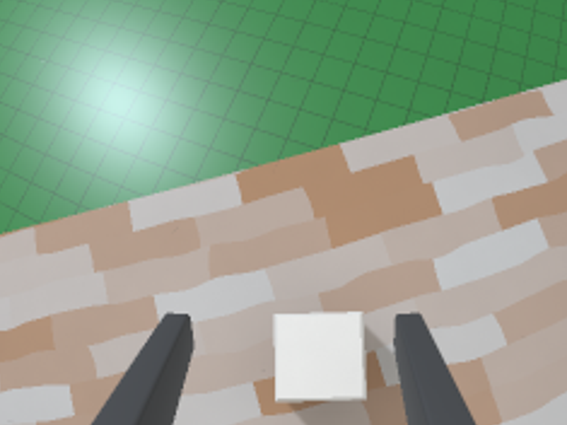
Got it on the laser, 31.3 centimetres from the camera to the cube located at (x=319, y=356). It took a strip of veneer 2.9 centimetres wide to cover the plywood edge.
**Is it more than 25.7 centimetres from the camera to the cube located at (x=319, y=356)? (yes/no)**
Yes

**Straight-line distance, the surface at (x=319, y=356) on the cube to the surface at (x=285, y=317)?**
Around 3 centimetres

